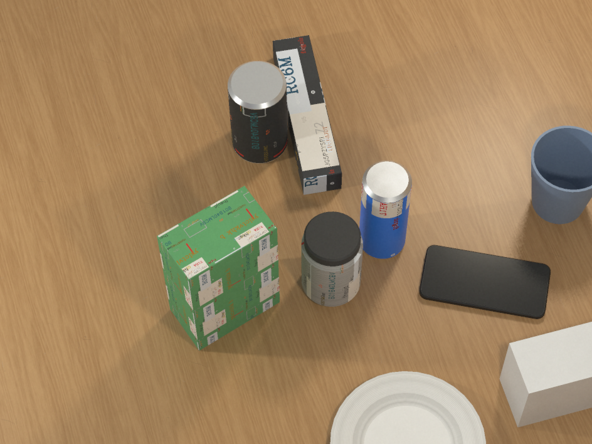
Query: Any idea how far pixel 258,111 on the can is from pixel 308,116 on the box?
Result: My estimate is 0.3 feet.
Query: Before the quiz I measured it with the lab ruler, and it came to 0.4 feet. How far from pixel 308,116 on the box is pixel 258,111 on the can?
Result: 0.4 feet
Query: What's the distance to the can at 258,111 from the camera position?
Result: Depth: 6.3 feet.
